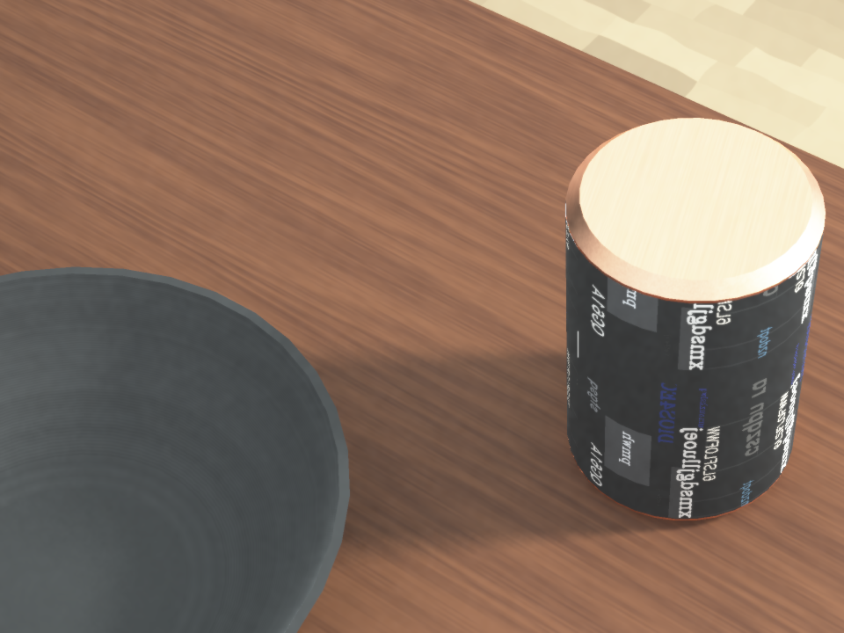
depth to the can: 0.486 meters
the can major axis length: 0.126 meters
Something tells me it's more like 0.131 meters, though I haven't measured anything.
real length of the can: 0.126 meters
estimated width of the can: 0.071 meters
